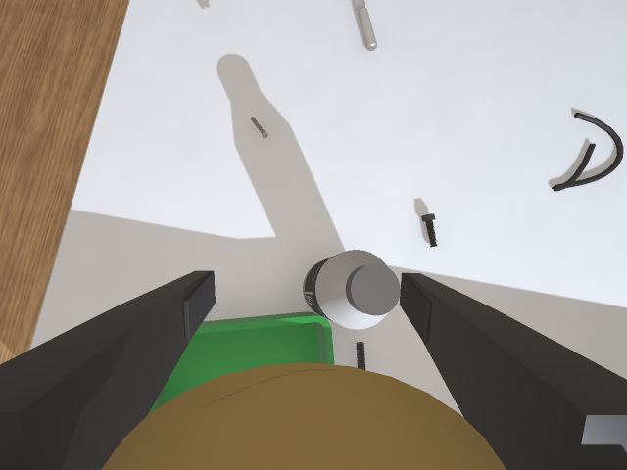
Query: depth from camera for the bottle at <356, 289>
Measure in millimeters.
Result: Around 201 mm.
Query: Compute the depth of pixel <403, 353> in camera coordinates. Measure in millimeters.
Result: Around 332 mm.
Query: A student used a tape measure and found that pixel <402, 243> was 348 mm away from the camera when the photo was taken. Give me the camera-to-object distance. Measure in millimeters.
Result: 348 mm.
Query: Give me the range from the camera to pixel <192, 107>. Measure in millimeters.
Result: Around 336 mm.
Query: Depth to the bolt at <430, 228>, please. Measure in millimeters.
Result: Around 345 mm.
